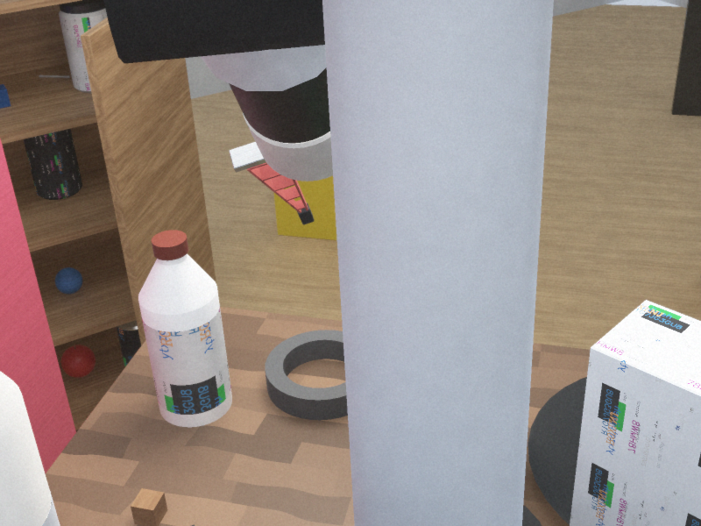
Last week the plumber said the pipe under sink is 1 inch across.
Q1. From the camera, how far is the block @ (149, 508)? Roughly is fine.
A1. approx. 29 inches

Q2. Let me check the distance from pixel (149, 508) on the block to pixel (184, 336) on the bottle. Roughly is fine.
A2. approx. 6 inches

